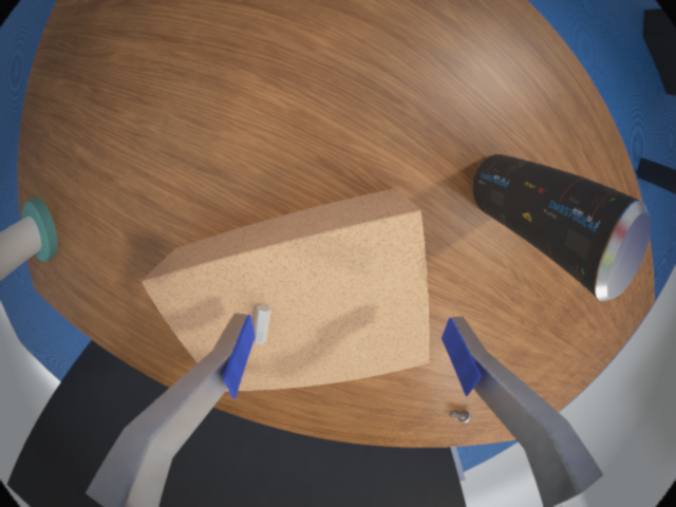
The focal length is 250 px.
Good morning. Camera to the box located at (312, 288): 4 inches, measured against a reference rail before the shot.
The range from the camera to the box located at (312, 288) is 4 inches.
